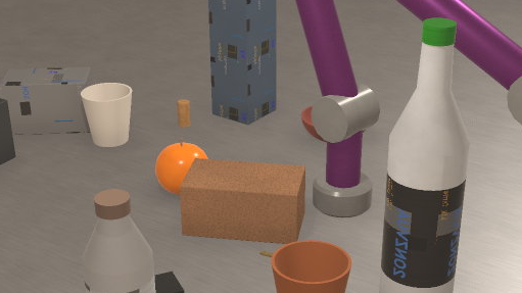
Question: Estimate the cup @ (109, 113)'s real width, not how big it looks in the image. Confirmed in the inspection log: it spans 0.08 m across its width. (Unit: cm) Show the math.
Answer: True size ≈ 8.0 cm (given)
Answer: 8.0 cm
